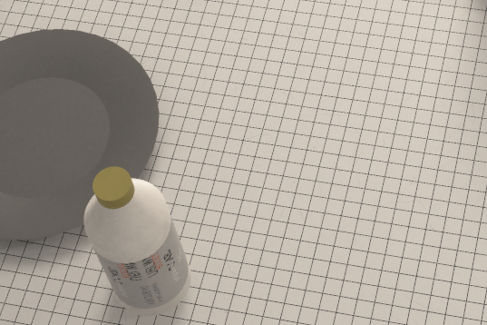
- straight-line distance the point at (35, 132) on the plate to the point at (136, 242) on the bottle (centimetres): 25.3
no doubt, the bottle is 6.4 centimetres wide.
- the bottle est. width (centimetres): 6.4
